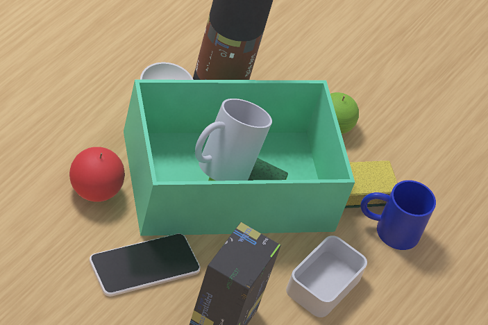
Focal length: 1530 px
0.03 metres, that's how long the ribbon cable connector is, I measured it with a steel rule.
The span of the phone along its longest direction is 0.15 metres.
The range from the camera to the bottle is 2.28 metres.
